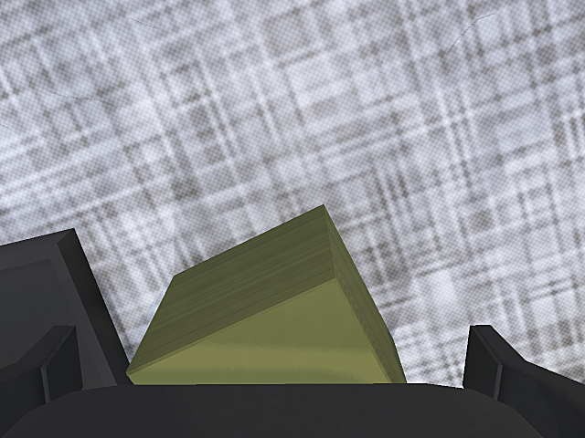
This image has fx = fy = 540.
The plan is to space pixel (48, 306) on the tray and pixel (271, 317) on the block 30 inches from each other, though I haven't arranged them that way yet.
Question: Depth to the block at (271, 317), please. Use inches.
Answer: Somewhere near 4.7 inches.

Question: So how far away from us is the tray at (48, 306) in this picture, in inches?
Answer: It's about 7 inches away.

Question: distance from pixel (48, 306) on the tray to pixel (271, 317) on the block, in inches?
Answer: ~3.7 inches

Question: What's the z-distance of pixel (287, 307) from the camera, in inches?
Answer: Depth: 4.7 inches.

